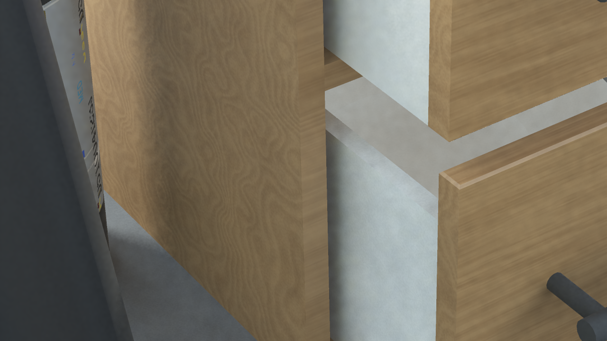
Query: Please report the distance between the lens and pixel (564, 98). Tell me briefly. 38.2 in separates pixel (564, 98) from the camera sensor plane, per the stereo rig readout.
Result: 38.2 in.
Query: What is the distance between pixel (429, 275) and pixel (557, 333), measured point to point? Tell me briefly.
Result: Straight line: 2.6 in.
